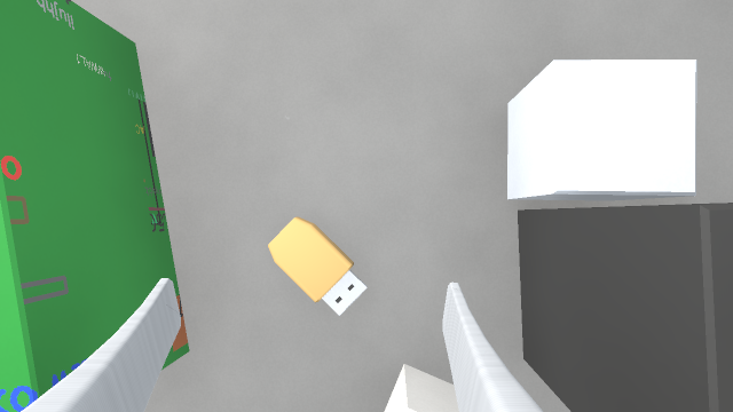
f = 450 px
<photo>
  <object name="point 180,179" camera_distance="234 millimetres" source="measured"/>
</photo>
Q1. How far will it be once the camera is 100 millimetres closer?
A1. 134 millimetres

